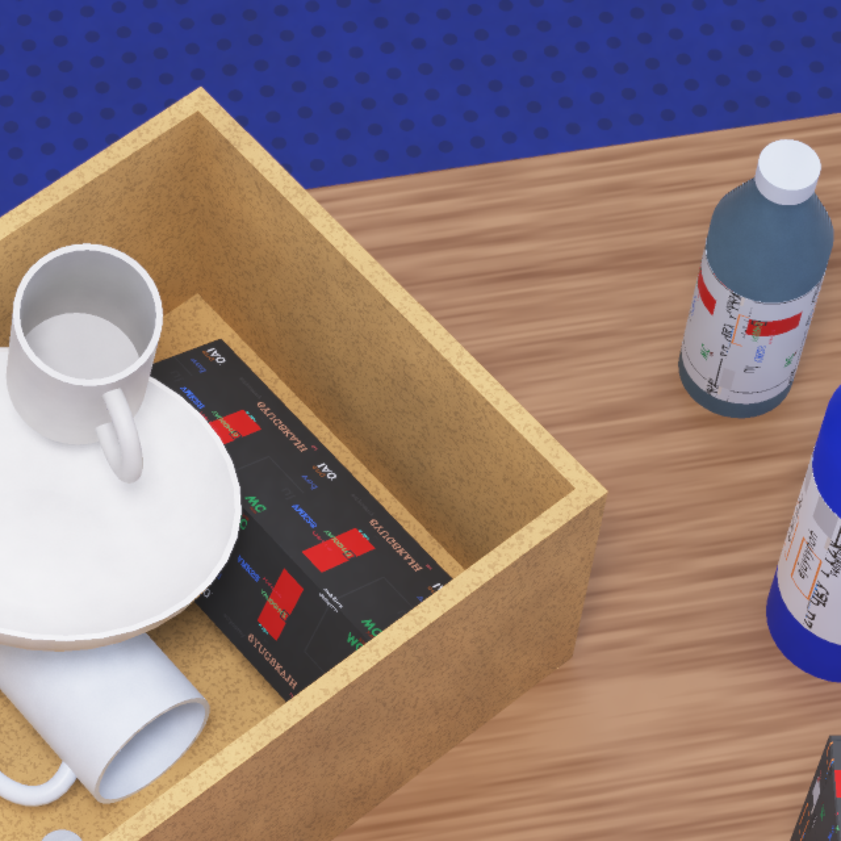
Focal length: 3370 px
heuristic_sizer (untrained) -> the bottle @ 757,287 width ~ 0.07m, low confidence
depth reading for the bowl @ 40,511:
1.66m.
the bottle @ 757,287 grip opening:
0.06m.
